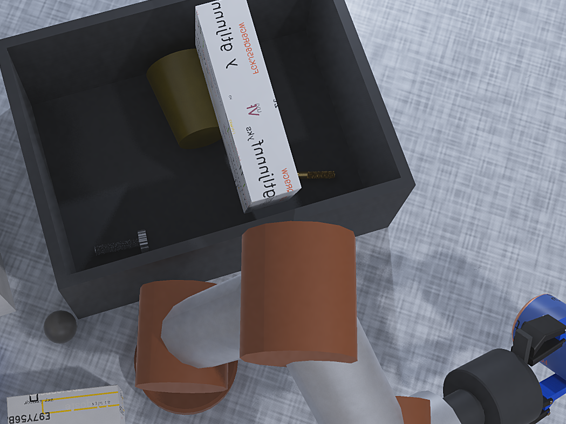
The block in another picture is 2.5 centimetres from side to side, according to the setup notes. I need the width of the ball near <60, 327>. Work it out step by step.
Distance: about 115.1 cm
Opposite edges: (43, 327), (76, 327)
Size in the image = 76 - 43 = 33 px
Focal length: about 980 px
Real size = distance * size in the image / focal length = 115.1 * 33 / 980 = 3.9 cm
